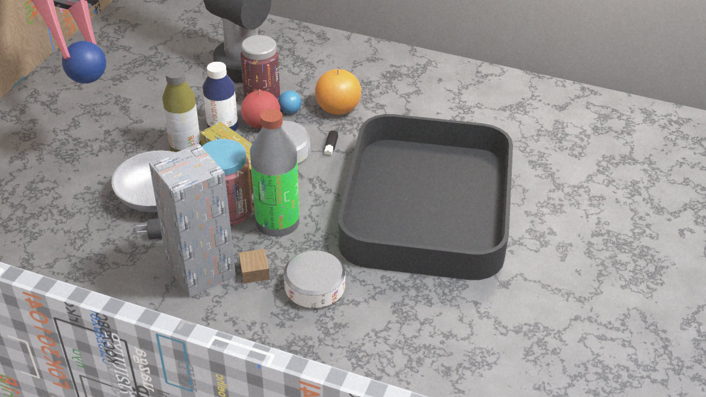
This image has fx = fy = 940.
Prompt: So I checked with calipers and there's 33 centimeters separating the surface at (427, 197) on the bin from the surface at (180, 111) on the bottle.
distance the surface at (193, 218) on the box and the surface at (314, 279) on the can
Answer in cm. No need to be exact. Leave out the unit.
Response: 15

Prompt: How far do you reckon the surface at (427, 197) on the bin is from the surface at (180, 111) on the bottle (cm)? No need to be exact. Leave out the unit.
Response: 33

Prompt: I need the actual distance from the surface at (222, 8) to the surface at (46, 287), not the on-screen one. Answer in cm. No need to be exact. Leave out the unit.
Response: 69

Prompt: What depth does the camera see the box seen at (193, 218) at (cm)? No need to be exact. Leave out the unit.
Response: 99

